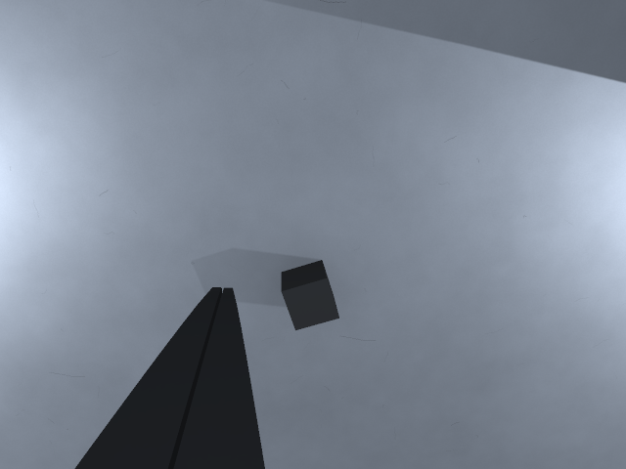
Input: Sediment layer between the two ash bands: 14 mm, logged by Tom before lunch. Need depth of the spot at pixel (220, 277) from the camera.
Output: 280 mm
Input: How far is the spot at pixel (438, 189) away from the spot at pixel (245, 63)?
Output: 141 mm
